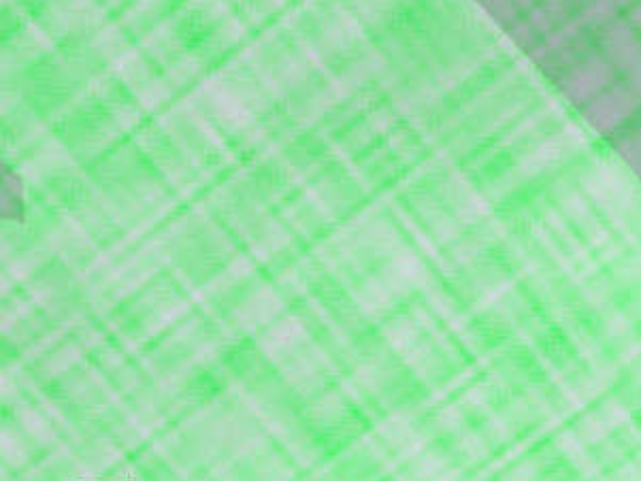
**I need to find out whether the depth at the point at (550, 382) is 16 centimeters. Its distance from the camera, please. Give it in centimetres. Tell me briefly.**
Maybe 18.4 centimeters.

